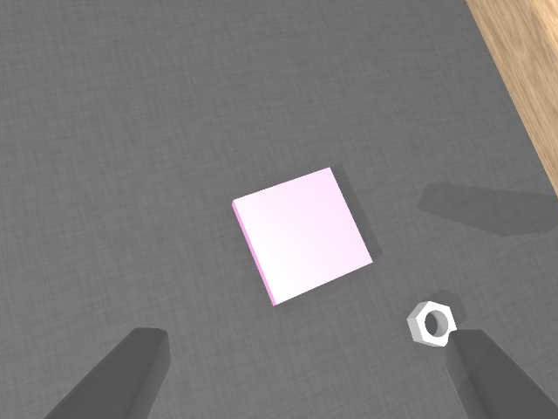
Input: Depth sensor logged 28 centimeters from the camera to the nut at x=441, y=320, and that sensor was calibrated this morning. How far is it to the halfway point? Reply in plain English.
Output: That would be 14 centimeters.
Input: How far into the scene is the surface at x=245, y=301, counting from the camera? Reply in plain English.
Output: Depth: 26.5 centimeters.
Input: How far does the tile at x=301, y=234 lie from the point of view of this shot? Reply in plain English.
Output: The camera is 27.3 centimeters from the tile at x=301, y=234.
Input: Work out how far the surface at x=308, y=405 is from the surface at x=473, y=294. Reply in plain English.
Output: It comes to 13 centimeters.
